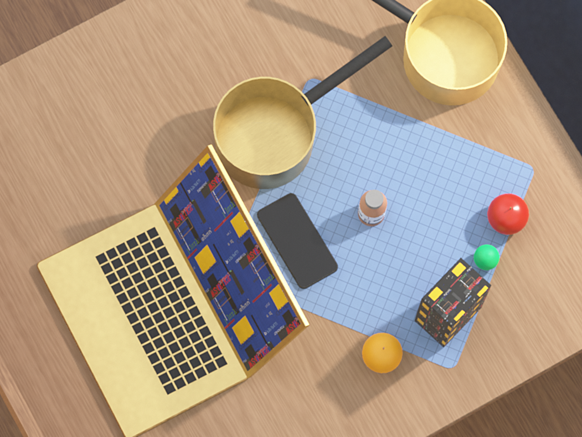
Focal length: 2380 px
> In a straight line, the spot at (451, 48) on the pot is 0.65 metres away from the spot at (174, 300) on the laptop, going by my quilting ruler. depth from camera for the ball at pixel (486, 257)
3.96 metres
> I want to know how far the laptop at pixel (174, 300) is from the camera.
3.96 metres
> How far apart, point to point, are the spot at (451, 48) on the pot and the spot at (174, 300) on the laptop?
0.65 metres
